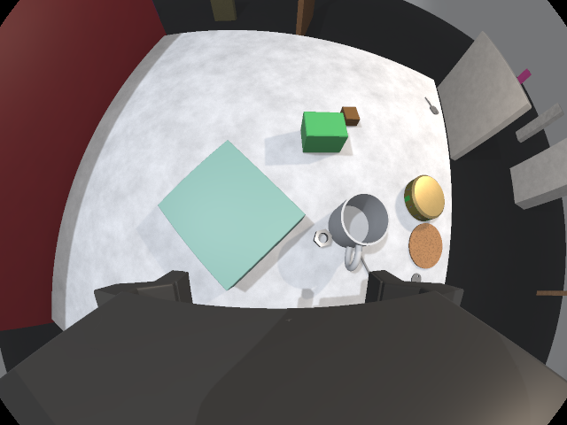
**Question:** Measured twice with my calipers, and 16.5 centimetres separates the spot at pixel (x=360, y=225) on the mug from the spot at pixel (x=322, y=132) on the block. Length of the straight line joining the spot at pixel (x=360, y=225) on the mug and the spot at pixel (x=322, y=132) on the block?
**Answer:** 16.5 centimetres, as you mentioned.

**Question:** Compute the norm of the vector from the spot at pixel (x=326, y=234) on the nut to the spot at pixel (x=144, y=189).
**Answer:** It comes to 34.9 centimetres.

